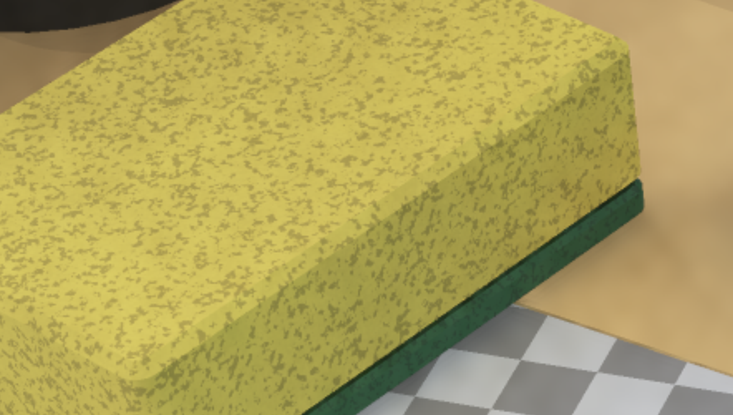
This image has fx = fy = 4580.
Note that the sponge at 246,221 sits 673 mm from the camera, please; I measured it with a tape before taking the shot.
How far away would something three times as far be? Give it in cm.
201.9 centimetres
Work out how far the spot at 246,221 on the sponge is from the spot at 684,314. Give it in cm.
Approximately 7.1 centimetres
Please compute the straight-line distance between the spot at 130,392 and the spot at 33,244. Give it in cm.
Approximately 3.6 centimetres
